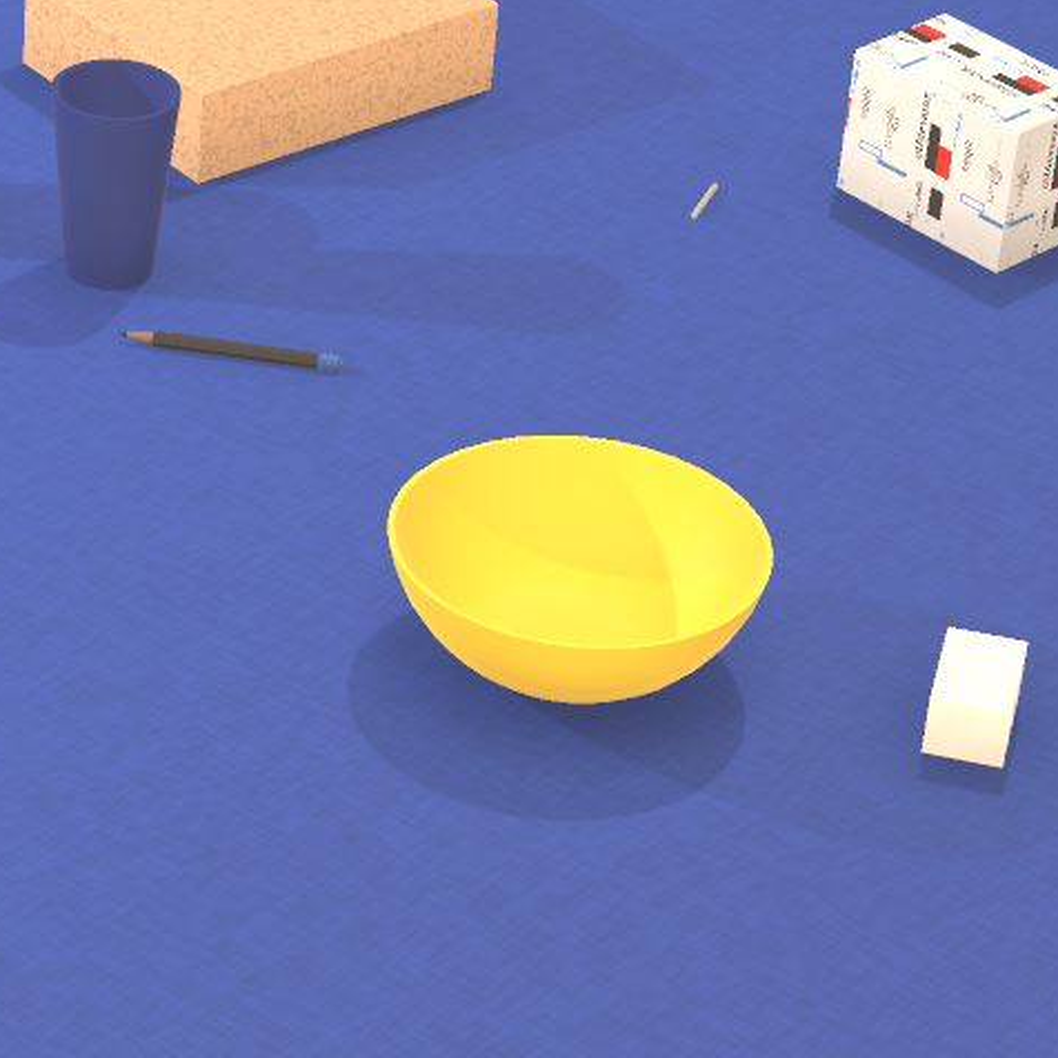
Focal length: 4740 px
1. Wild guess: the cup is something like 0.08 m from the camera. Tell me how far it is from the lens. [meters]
2.37
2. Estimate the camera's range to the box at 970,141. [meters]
2.48
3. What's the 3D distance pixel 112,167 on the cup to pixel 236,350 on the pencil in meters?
0.11
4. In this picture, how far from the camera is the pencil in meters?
2.36
